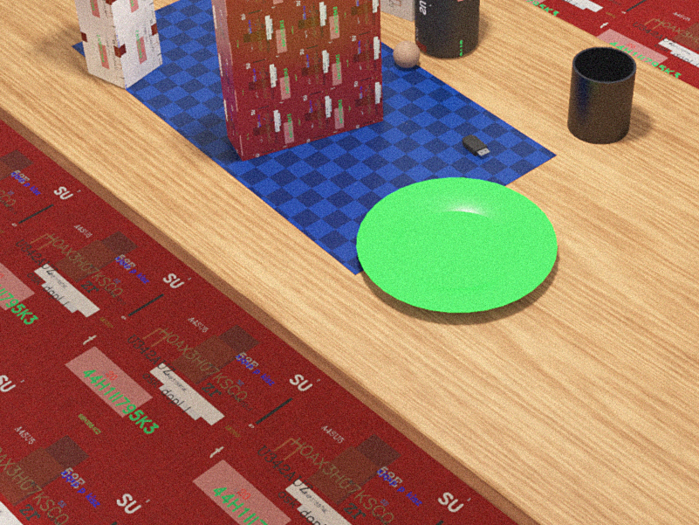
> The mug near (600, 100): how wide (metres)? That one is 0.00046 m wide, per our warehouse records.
I think there's been a mix-up: it looks like 0.08 m, not 0.00046 m.
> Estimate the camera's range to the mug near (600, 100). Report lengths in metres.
Approx. 1.68 m.
